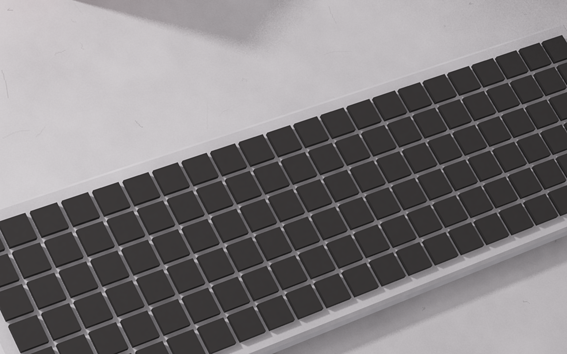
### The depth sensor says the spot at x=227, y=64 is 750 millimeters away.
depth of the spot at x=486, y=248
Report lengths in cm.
73.3 centimetres

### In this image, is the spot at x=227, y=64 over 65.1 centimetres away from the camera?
yes

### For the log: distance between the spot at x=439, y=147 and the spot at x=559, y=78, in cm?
7.9 centimetres

